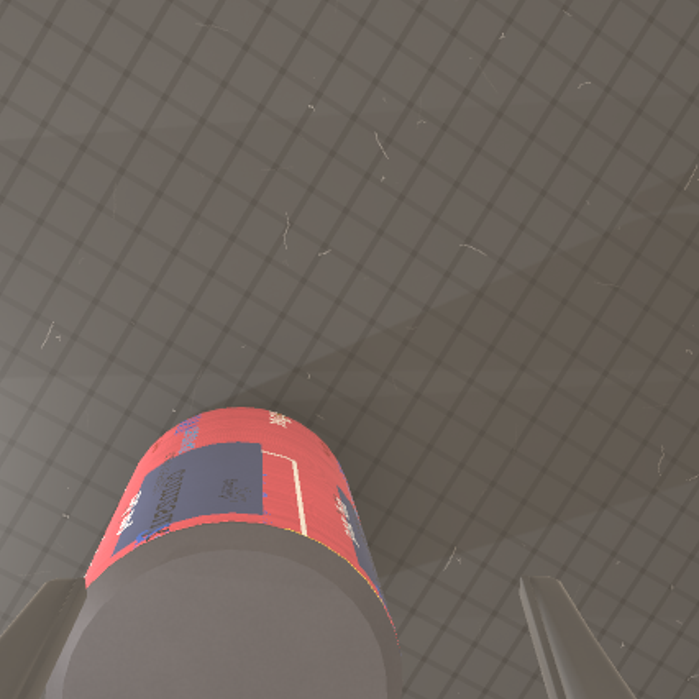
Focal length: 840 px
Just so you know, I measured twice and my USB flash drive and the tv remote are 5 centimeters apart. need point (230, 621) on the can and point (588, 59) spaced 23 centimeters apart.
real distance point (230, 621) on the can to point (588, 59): 21 centimeters.
